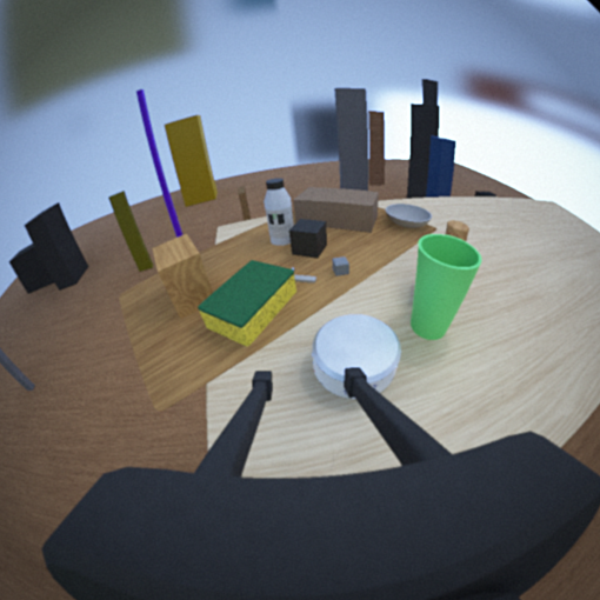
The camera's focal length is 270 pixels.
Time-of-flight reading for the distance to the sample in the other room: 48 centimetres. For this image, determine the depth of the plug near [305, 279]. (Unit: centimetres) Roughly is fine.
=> Approximately 37 centimetres.
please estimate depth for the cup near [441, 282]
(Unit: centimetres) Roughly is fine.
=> Approximately 22 centimetres.
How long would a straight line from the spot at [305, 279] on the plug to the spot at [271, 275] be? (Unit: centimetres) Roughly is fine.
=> Approximately 6 centimetres.
